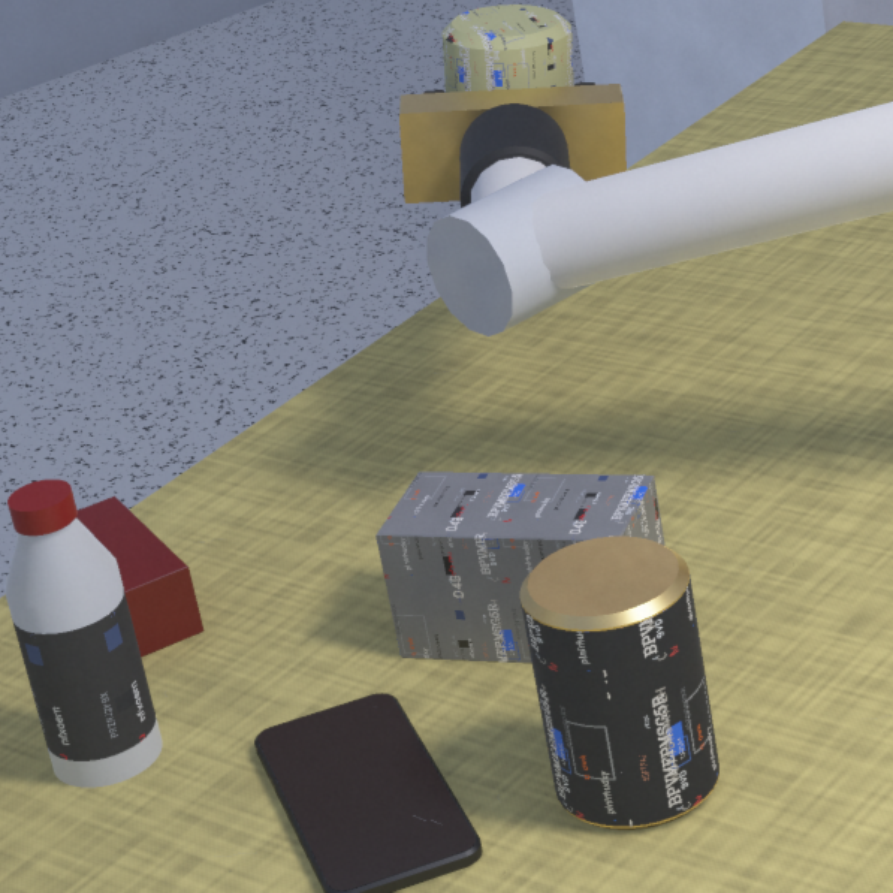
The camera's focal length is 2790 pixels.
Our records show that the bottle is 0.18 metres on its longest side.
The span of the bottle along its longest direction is 0.18 metres.
